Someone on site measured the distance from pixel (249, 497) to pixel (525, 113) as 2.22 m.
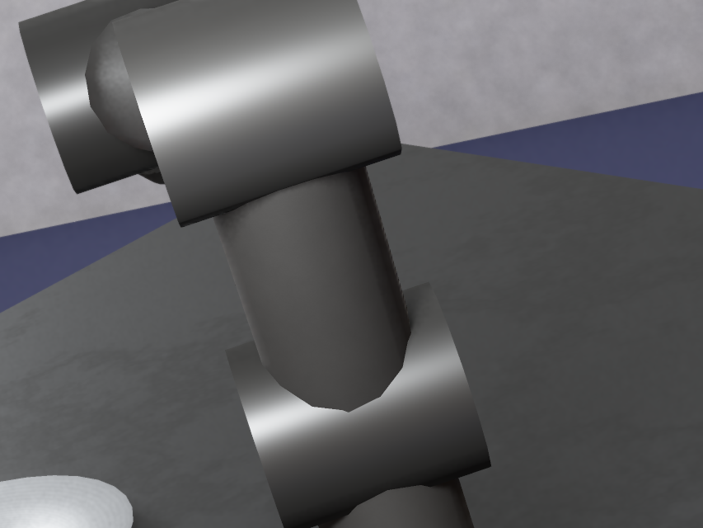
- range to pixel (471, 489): 1.37 m.
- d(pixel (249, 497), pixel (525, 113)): 2.22 m.
